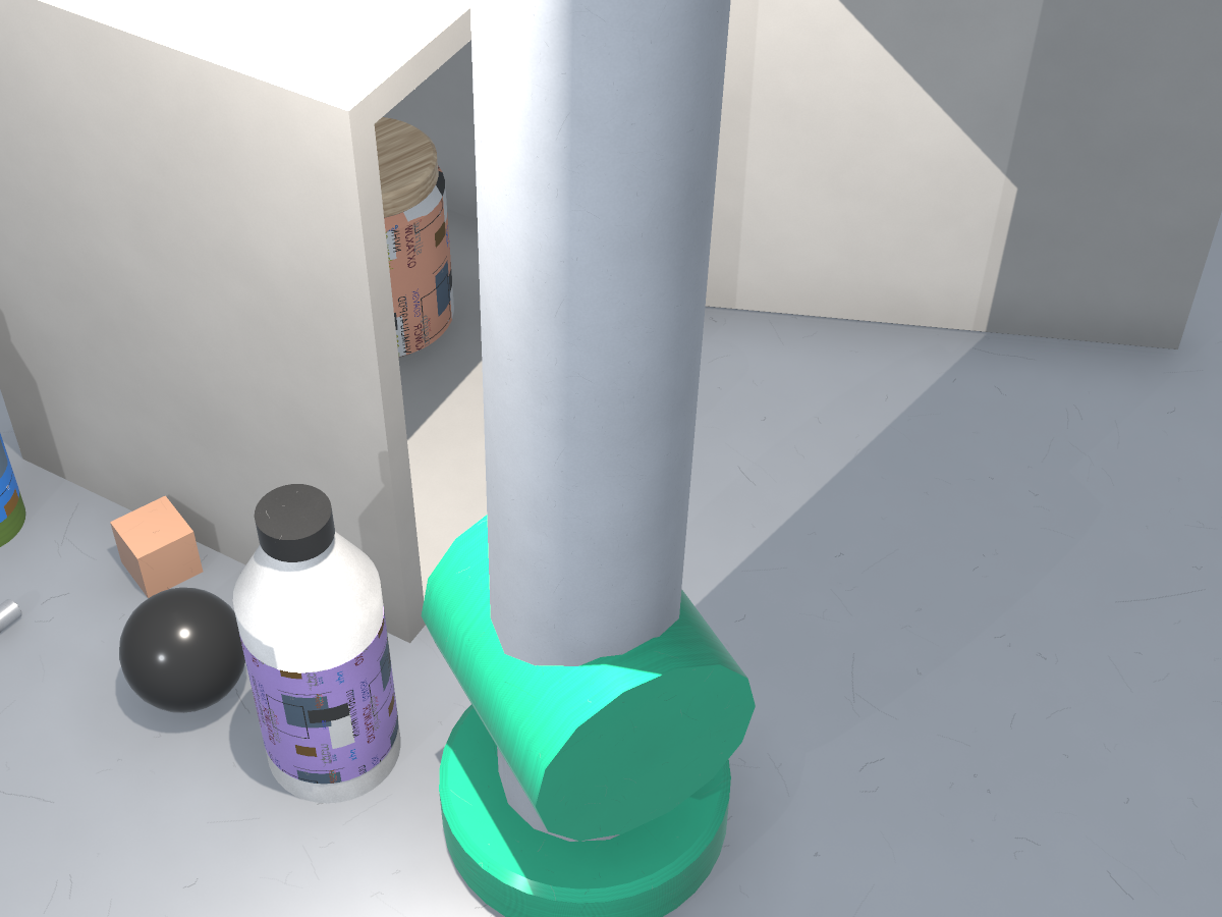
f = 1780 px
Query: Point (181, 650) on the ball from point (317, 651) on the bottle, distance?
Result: 10.1 centimeters
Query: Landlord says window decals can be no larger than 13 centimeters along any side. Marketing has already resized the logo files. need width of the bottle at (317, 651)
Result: 5.8 centimeters
